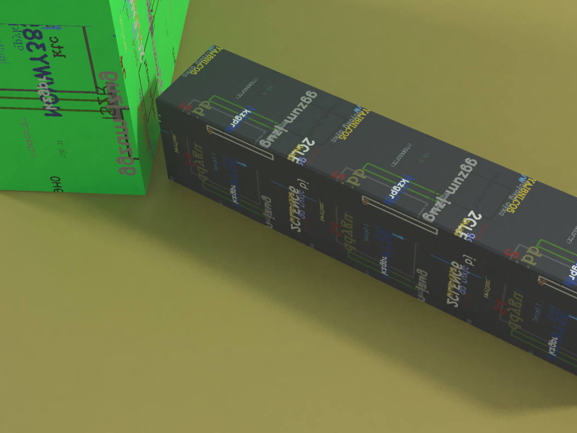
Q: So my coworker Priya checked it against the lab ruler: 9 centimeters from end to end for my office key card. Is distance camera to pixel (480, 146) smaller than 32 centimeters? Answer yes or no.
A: no
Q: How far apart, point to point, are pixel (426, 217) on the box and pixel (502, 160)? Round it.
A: 9 centimeters
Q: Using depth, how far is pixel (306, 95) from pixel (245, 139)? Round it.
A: 3 centimeters
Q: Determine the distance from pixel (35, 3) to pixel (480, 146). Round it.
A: 19 centimeters
